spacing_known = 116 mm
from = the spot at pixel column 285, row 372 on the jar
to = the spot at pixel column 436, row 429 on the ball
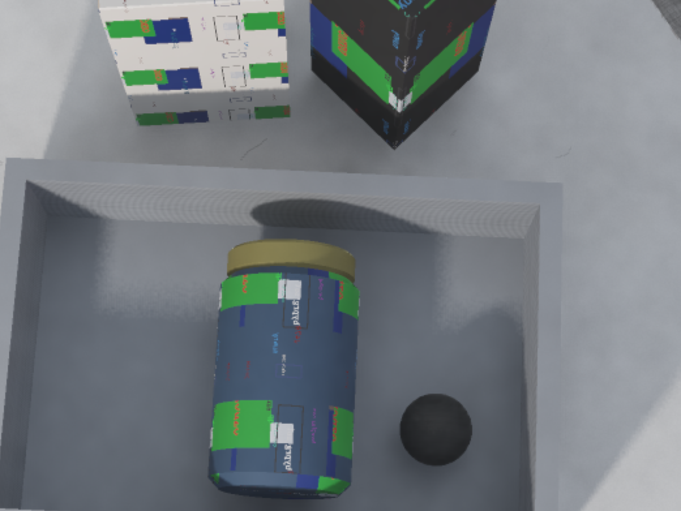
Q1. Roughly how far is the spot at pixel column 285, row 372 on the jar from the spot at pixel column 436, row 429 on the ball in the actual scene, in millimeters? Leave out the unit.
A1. 116

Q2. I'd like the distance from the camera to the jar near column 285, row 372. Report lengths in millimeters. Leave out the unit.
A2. 1060

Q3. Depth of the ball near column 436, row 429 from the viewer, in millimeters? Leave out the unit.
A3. 1099

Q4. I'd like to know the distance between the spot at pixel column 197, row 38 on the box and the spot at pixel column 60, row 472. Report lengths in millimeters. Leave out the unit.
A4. 324

